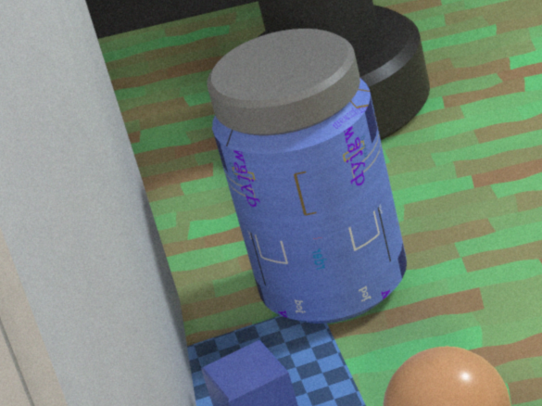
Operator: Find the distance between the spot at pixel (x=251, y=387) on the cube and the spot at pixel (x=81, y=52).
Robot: Roughly 13.4cm.
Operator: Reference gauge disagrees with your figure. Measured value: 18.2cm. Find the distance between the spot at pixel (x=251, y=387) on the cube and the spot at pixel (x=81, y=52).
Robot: The answer is 18.2cm.
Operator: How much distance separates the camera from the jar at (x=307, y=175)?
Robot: That's 81.2cm.
